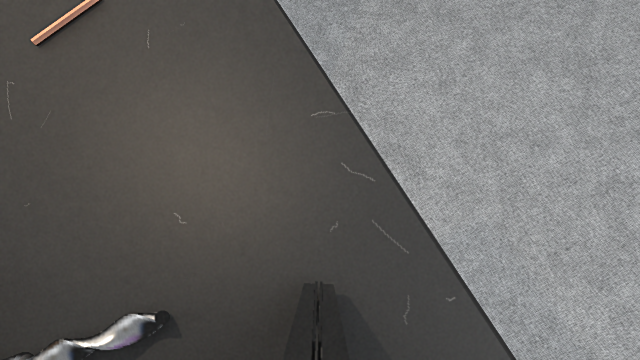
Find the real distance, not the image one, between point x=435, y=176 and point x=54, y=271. 103.5 centimetres
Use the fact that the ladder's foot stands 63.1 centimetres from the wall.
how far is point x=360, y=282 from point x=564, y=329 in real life 101.5 centimetres
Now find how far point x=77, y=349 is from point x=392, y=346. 12.1 centimetres
